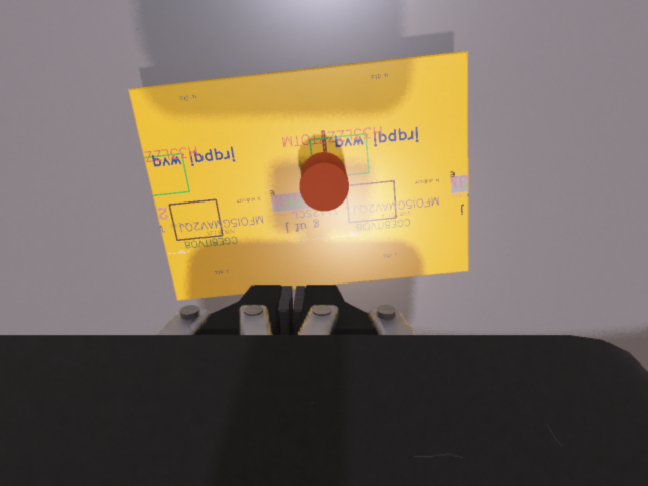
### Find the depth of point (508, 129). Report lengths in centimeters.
The camera sees point (508, 129) at a depth of 30.5 cm.

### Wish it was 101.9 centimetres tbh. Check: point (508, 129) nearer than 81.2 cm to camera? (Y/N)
Y.

